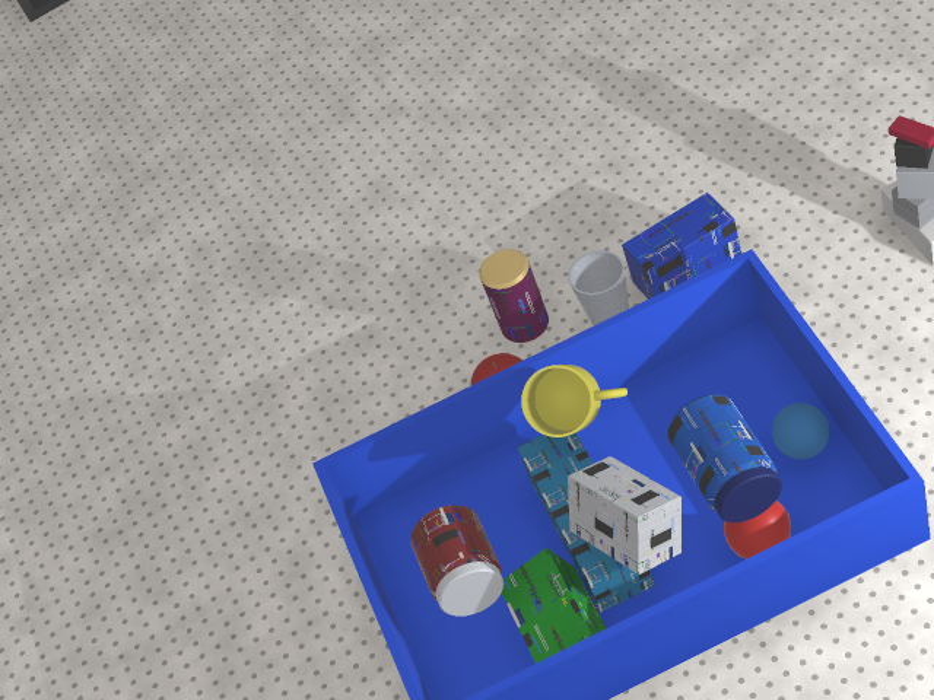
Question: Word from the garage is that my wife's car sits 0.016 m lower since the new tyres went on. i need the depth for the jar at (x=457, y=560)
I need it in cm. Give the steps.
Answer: Actual size ~ 8.3 cm
Edges: (423, 575), (489, 545)
Size in pixels = sqrt((489 - 423)**2 + (575 - 545)**2) = 72 px
Focal length ~ 1690 px
Distance from the camera = focal length * actual size / size in pixels = 1690 * 8.3 / 72 = 194.8 cm
